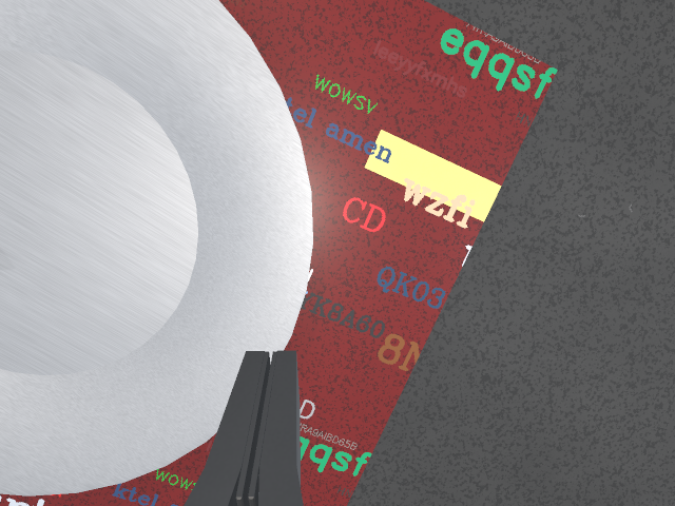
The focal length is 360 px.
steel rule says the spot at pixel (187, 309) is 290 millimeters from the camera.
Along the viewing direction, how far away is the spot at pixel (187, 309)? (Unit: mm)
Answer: 290 millimeters.
